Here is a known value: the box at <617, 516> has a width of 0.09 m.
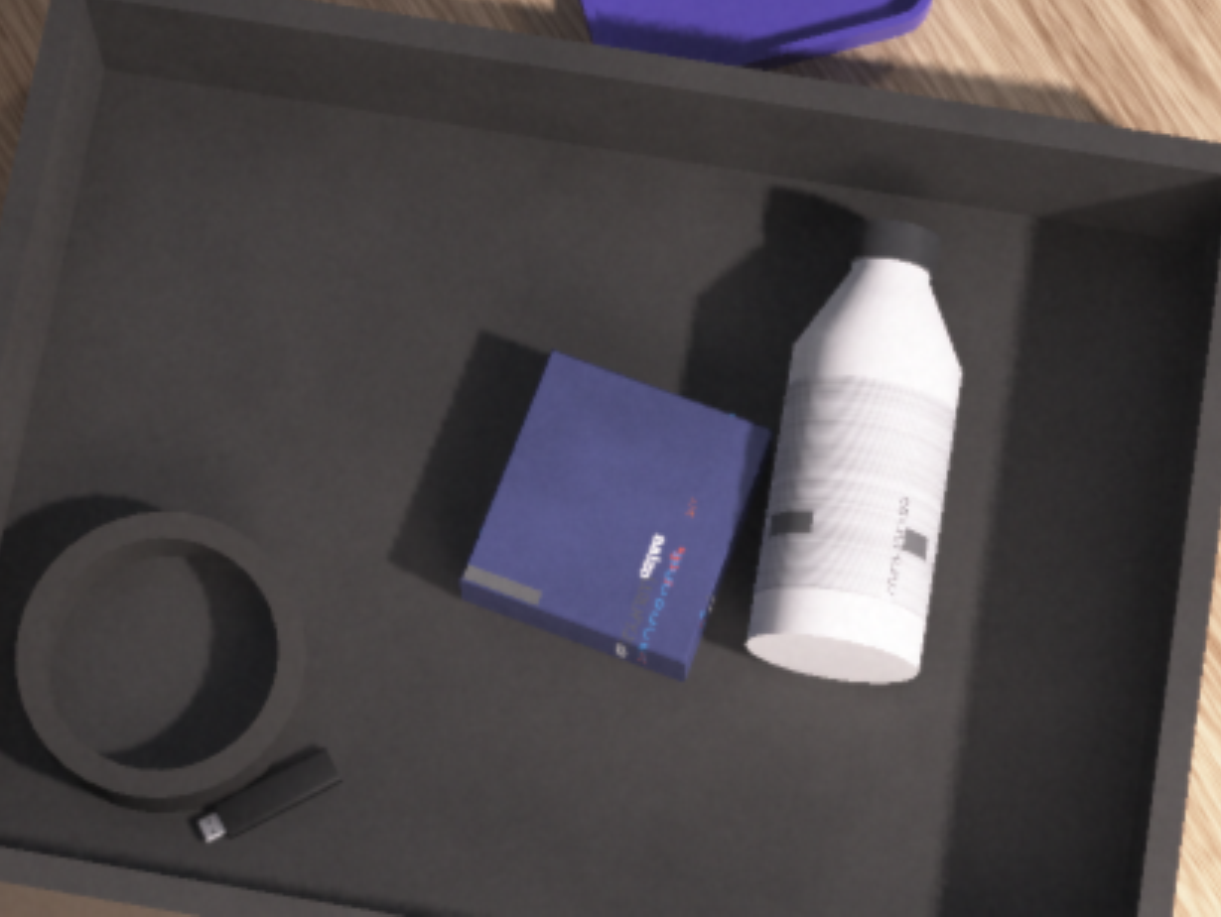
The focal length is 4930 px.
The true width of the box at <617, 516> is 0.09 m.
